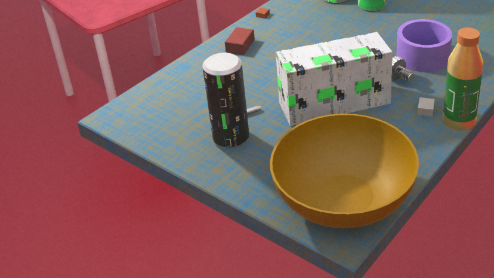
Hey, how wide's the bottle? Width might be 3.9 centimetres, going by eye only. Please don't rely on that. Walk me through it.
Distance ≈ 98.8 cm
Edge pixels: (446, 76), (481, 80)
Size in pixels = sqrt((481 - 446)^2 + (80 - 76)^2) = 35 px
Focal length ≈ 700 px
Real size = distance * size in pixels / focal length = 98.8 * 35 / 700 = 4.9 cm
